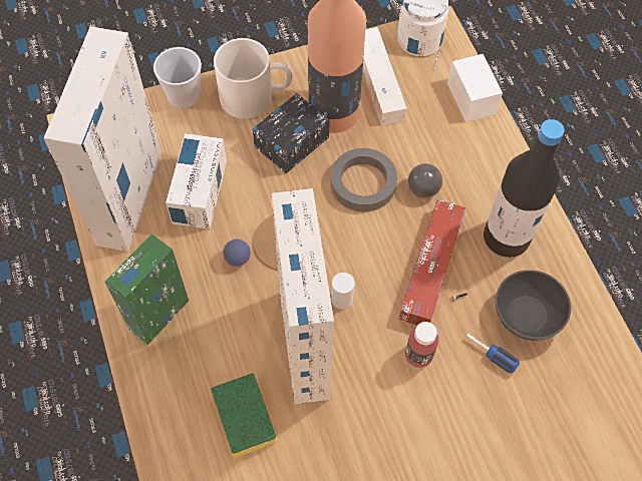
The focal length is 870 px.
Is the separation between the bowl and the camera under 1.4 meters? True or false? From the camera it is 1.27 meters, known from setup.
true
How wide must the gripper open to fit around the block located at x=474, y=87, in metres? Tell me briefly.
0.07 meters
